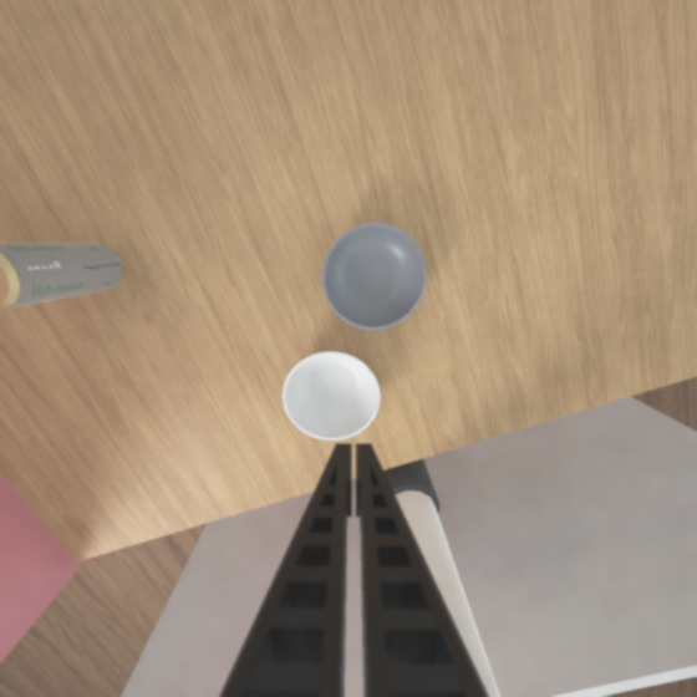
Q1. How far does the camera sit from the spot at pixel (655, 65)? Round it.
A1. 13 inches

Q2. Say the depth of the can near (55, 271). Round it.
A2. 11 inches

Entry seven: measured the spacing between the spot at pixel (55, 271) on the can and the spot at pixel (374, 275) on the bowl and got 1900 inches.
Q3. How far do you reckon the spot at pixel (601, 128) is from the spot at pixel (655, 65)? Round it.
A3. 3 inches

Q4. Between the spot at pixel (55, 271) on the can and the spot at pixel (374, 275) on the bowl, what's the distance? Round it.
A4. I think there's been a mix-up: it looks like 12 inches, not 1900 inches.

